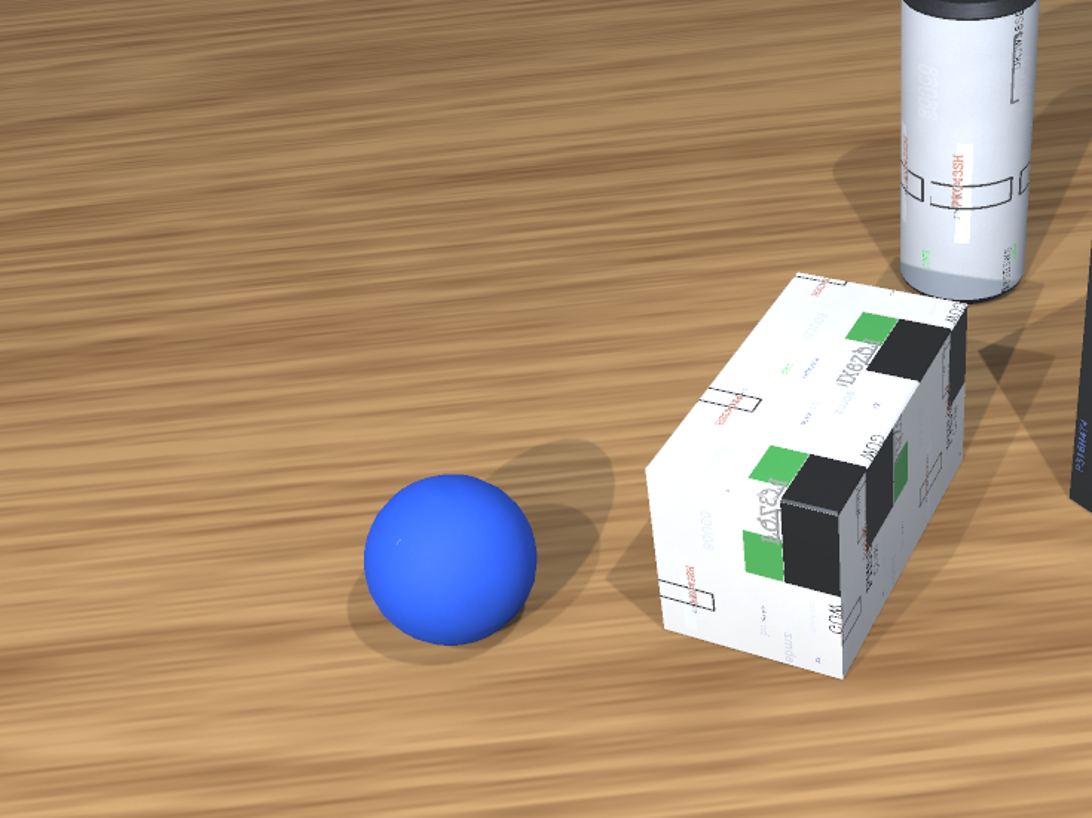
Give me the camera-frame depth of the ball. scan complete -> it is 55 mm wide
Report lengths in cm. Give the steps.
Physical span = 5.5 cm (from the question)
Opposite edges: (364, 559), (535, 559)
Span in the image = 535 - 364 = 171 px
Focal length ~ 1620 px
Depth = focal length * physical span / span in the image = 1620 * 5.5 / 171 = 52.1 cm
